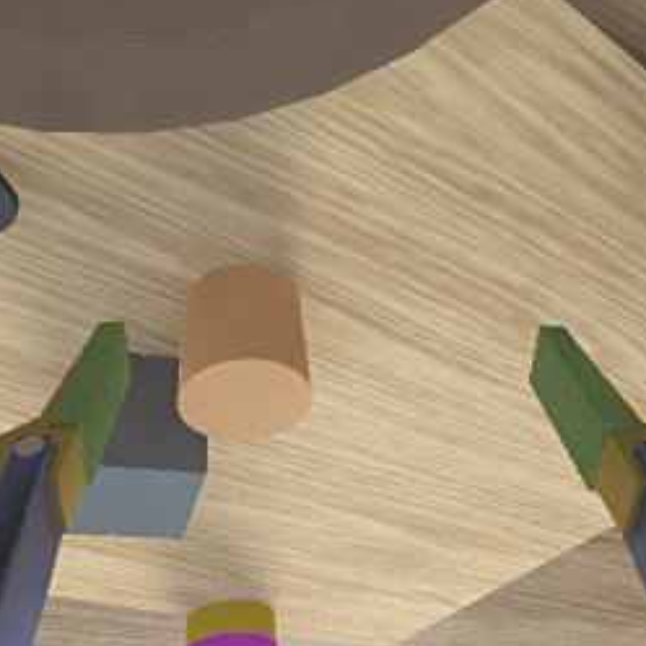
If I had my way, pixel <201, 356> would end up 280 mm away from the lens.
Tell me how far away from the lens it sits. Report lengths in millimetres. ~161 mm.
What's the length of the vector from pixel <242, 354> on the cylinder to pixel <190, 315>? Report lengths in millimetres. ~27 mm.
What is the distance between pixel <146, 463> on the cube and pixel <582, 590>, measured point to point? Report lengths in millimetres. ~326 mm.
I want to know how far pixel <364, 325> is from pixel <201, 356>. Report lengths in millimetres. ~64 mm.
